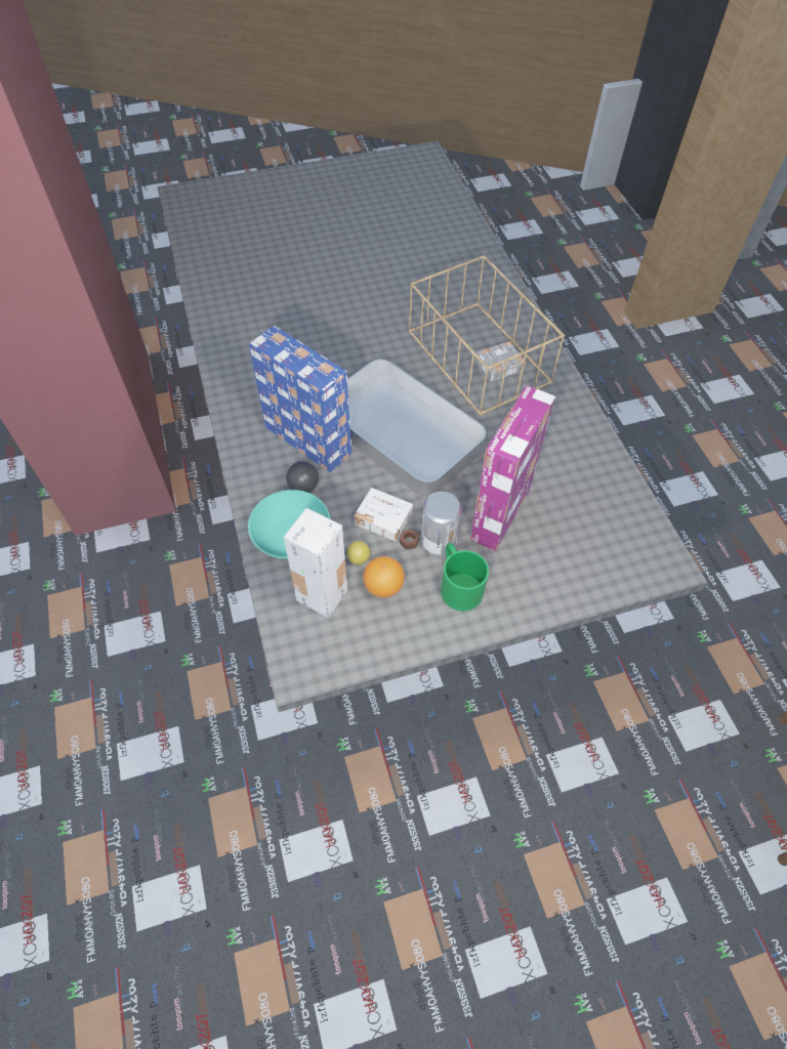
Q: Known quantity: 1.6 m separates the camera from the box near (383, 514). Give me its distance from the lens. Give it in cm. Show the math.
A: Depth = 160.0 cm (as stated)
So the depth is 160.0 cm.
